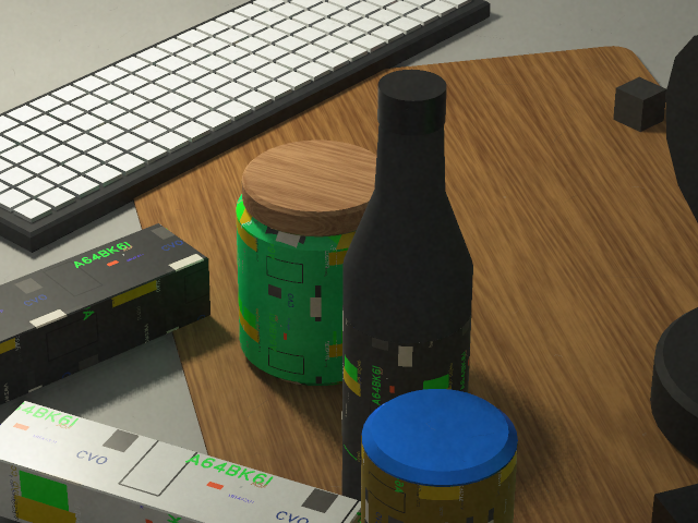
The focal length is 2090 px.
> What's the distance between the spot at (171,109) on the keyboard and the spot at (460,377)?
around 17.4 inches
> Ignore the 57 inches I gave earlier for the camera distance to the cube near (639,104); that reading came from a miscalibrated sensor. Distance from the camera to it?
around 53 inches
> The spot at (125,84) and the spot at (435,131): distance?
around 20 inches
